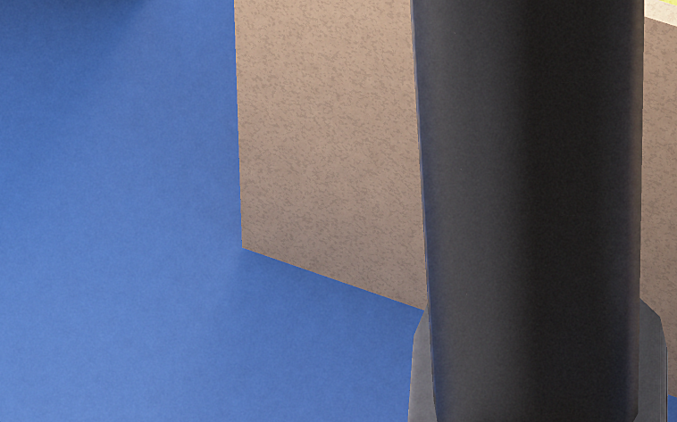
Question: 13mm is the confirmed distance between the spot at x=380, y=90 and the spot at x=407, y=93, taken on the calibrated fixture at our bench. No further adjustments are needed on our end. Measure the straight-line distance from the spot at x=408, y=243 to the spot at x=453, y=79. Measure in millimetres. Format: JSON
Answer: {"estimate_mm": 399}

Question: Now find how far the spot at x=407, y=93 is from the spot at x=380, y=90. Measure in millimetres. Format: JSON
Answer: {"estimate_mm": 13}

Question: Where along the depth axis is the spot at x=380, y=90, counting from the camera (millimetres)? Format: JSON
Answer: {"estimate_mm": 1435}

